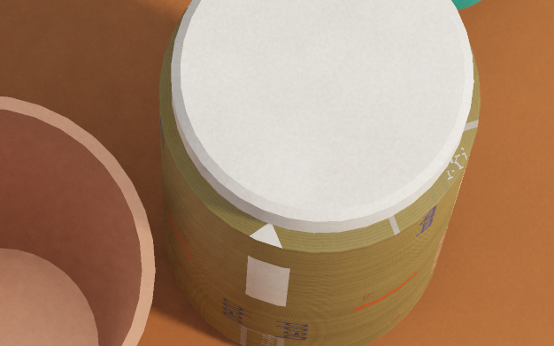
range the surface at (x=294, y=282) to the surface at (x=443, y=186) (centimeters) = 5
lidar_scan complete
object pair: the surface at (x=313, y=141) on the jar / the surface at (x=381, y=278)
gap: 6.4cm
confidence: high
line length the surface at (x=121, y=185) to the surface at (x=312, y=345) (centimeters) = 8.4
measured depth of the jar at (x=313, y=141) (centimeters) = 72.7
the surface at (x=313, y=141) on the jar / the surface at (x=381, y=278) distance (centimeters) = 6.4
